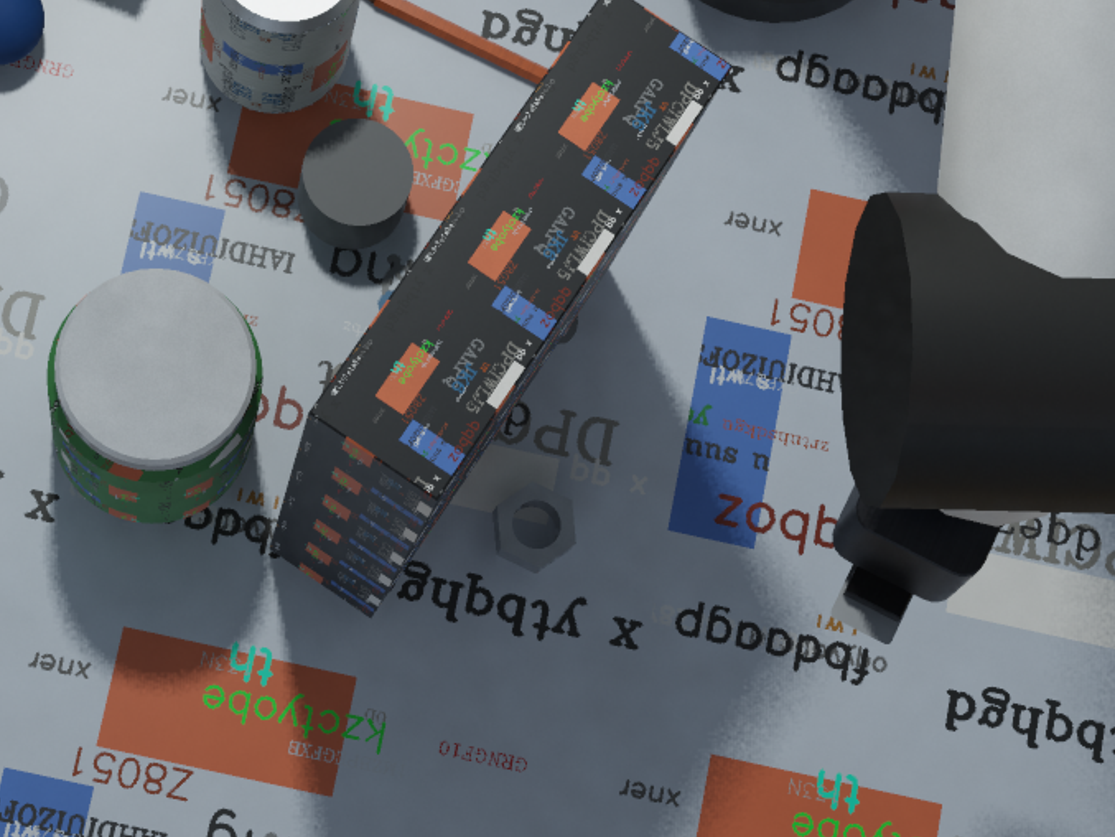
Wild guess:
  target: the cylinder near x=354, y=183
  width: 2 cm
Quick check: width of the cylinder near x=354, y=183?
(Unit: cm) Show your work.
Depth ≈ 136.5 cm
Opposite edges: (301, 170), (408, 197)
Apparent size = √((408 − 301)² + (197 − 170)²) = 110 px
Focal length ≈ 3220 px
True size = depth × apparent size ÷ focal length = 136.5 × 110 ÷ 3220 = 4.7 cm
